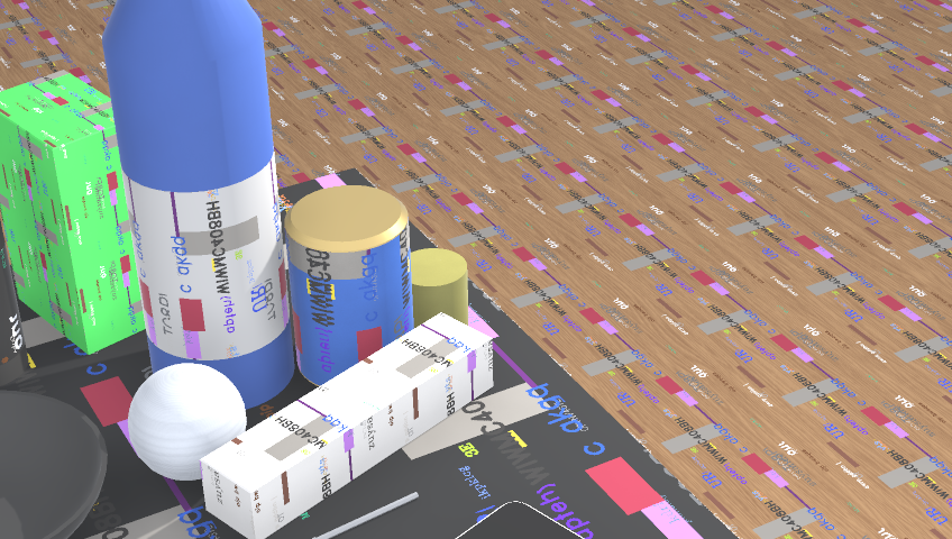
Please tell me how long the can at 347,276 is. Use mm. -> 107 millimeters end to end.
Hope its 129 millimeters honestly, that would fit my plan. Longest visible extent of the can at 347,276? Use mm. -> Looks like 107 millimeters.
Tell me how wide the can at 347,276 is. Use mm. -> Somewhere near 72 millimeters.
